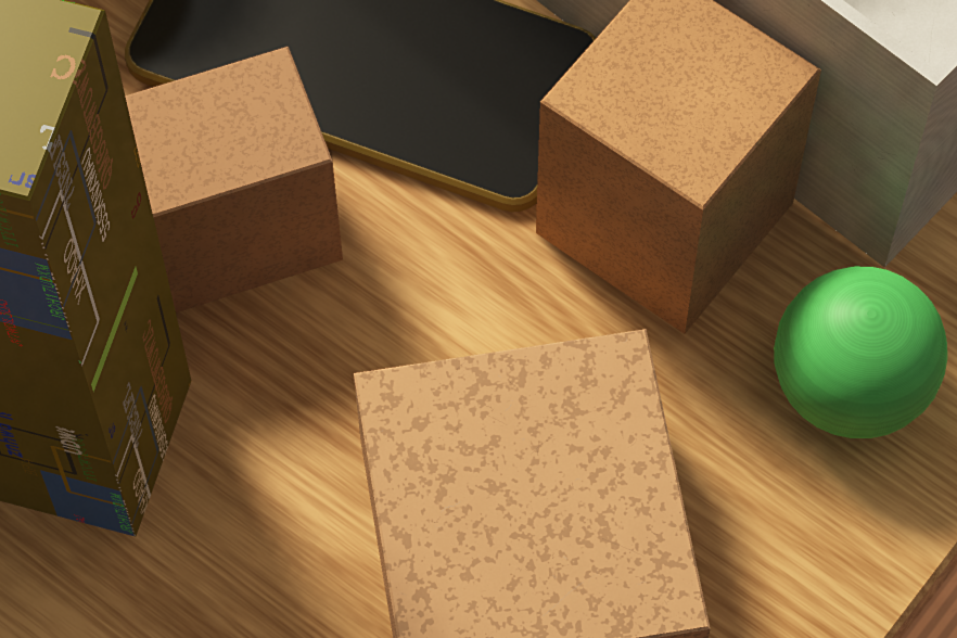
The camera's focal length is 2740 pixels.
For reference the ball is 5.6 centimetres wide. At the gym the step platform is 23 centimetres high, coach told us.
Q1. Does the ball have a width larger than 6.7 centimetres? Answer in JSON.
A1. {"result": false}

